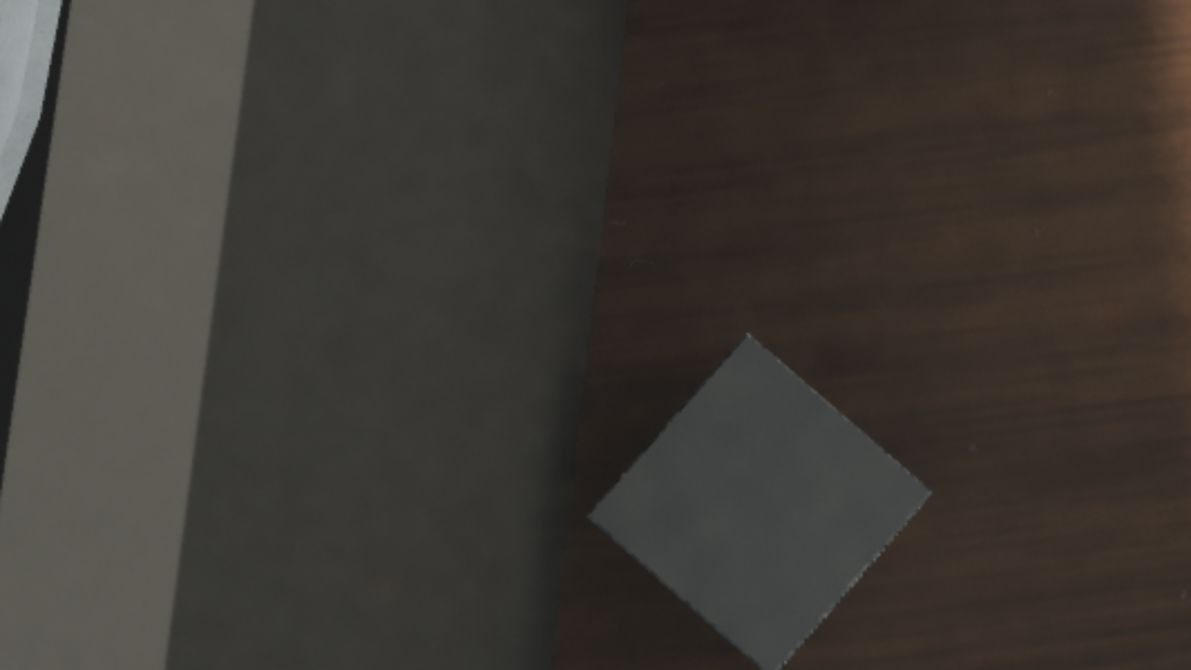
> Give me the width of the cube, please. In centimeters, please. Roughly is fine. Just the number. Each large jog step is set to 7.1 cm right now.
4
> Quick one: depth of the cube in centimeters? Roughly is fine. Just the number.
32
